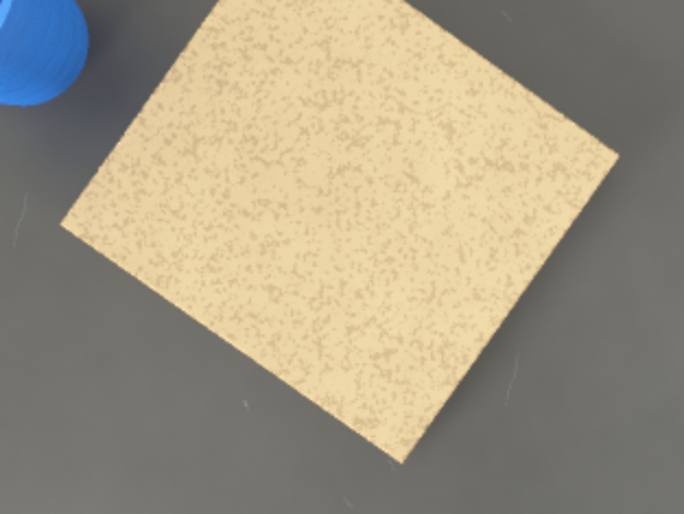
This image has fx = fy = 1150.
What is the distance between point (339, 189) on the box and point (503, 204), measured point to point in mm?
About 60 mm.
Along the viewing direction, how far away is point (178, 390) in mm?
The camera is 463 mm from point (178, 390).
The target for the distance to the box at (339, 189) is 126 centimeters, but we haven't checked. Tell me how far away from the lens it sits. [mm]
About 429 mm.
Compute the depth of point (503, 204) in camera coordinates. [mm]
Looks like 421 mm.
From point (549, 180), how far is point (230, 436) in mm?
That's roughly 159 mm.
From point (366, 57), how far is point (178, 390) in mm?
Around 148 mm, point to point.
